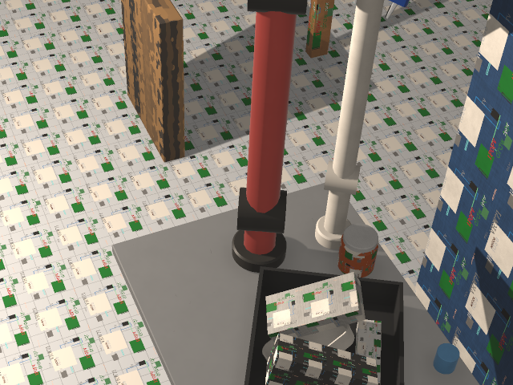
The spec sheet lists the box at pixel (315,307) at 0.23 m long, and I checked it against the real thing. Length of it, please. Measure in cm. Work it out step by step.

Real size = 23.0 cm (from the question)
Answer: 23.0 cm
